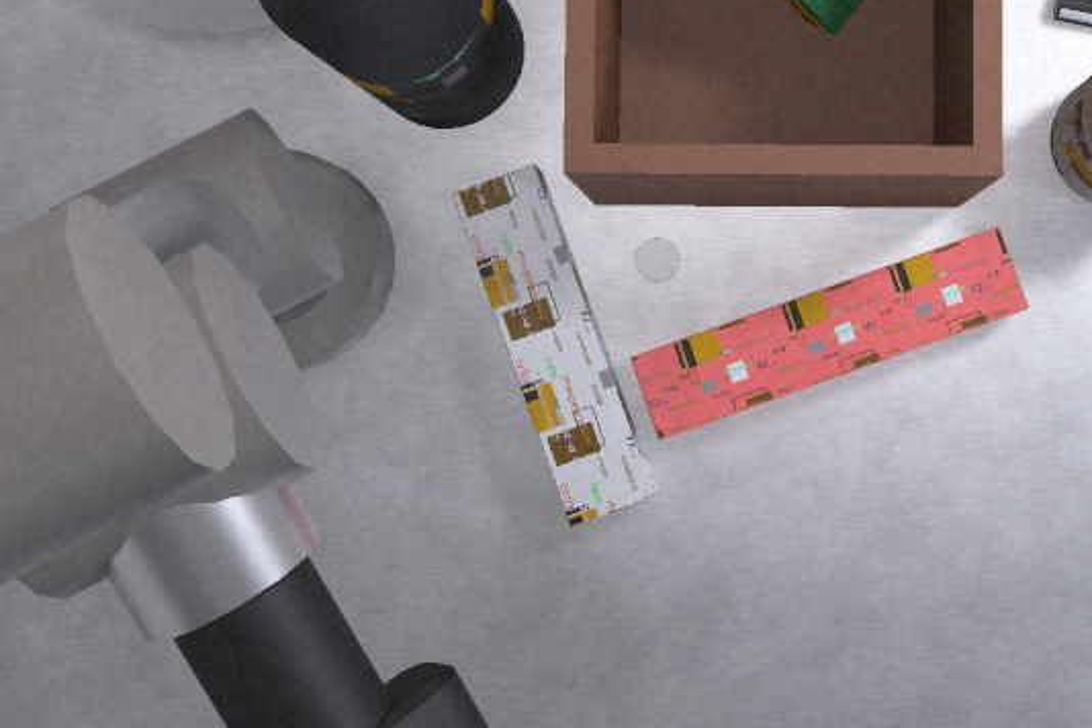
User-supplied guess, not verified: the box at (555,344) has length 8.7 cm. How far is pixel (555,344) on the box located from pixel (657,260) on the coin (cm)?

7.8 cm

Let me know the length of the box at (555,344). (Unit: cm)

18.6 cm

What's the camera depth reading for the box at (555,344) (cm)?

92 cm

